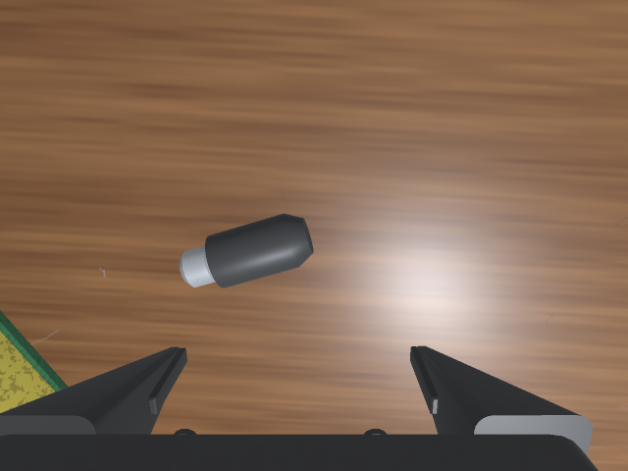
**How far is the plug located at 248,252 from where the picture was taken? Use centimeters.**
Looks like 15.1 cm.

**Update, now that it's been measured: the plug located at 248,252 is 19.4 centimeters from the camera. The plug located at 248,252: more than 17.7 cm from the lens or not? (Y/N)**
Y

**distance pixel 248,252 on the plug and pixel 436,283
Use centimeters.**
I get 10.9 cm.

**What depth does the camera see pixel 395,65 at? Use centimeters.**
19.6 cm from the camera.

